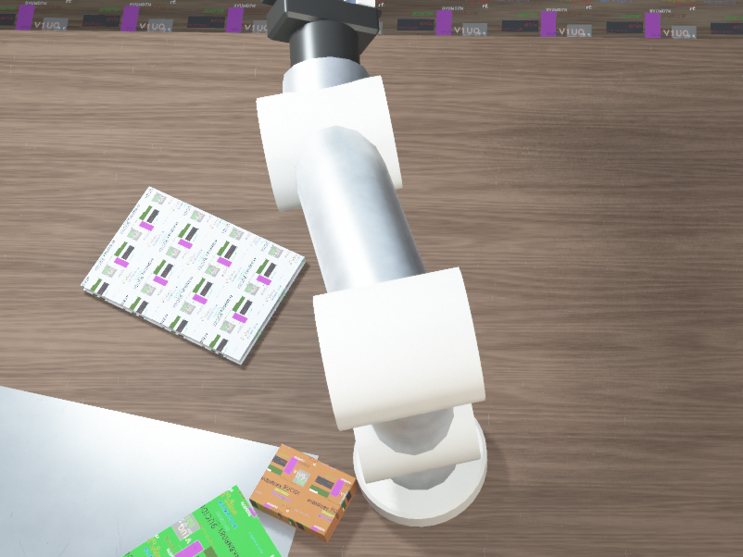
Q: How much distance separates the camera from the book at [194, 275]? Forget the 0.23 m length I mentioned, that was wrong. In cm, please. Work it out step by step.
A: Real size ≈ 21.3 cm
Opposite edges: (114, 236), (274, 311)
Size in the image = √((274 - 114)² + (311 - 236)²) = 177 px
Focal length ≈ 1660 px
Depth = focal length × real size / size in the image = 1660 × 21.3 / 177 = 199.8 cm
